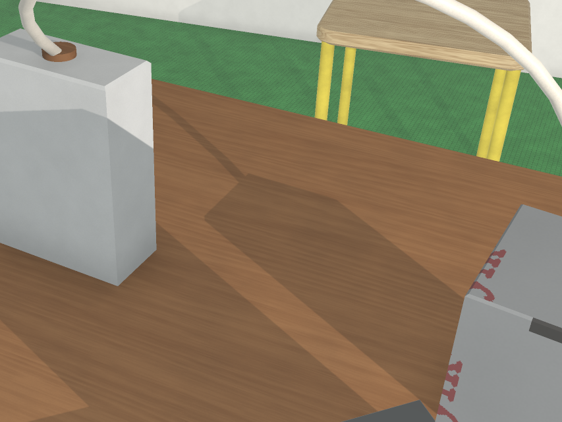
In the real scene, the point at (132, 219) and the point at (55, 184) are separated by 57 mm, point to point.
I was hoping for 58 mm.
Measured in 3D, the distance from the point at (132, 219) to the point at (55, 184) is 57 mm.
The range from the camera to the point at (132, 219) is 560 mm.
